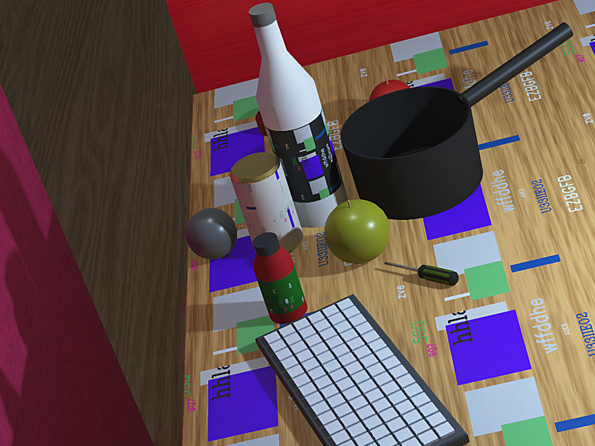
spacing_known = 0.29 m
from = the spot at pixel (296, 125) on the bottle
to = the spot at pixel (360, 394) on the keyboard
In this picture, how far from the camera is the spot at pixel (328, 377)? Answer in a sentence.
The depth is 1.21 m.
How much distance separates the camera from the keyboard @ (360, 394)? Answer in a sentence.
That's 1.18 m.
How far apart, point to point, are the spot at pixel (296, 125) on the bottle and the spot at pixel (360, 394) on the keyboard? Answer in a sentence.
I get 0.29 m.
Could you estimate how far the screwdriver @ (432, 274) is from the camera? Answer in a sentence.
That's 1.29 m.
